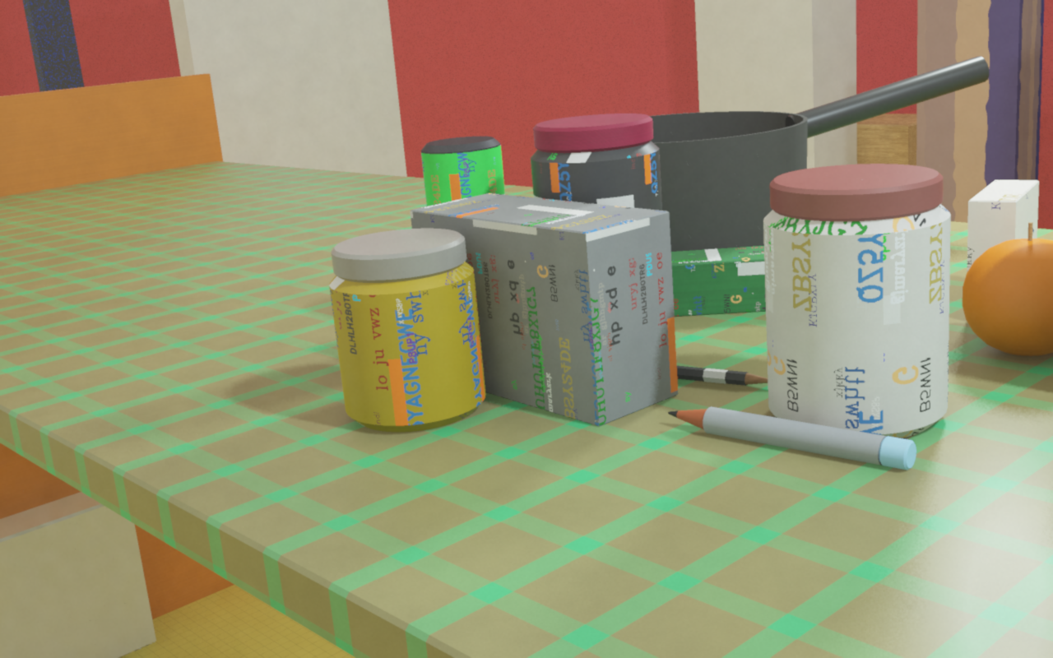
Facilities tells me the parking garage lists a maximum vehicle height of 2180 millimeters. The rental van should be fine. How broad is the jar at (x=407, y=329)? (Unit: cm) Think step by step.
Depth ≈ 63.6 cm
Edges: (336, 339), (478, 321)
Apparent size = √((478 − 336)² + (339 − 321)²) = 143 px
Focal length ≈ 1170 px
Real size = depth × apparent size ÷ focal length = 63.6 × 143 ÷ 1170 = 7.8 cm
